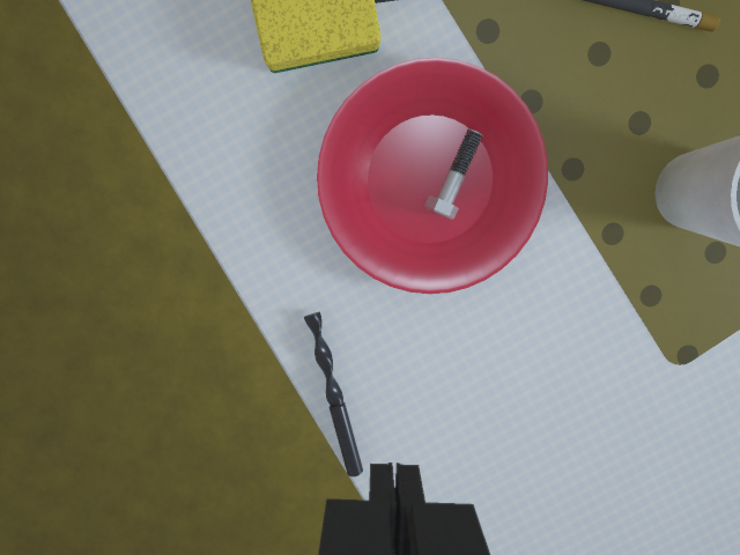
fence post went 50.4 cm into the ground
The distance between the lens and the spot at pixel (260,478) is 113.4 cm.
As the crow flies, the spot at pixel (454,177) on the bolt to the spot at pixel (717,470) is 30.2 cm.
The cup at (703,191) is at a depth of 31.1 cm.
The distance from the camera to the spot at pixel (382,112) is 34.9 cm.
